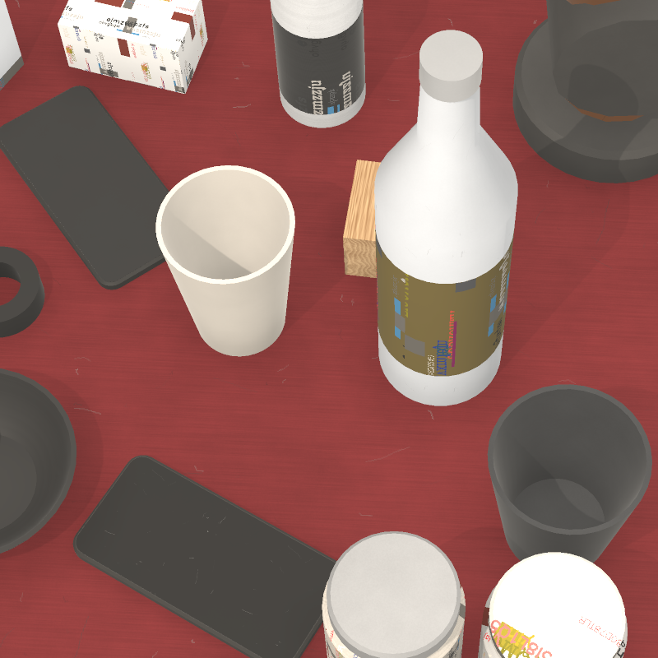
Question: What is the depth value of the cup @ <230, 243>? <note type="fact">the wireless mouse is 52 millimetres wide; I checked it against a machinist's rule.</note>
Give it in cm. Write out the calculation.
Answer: True span ≈ 7.5 cm
Edges: (177, 285), (293, 231)
Span in the image = √((293 − 177)² + (285 − 231)²) = 128 px
Focal length ≈ 1800 px
Depth = focal length × true span / span in the image = 1800 × 7.5 / 128 = 105.5 cm
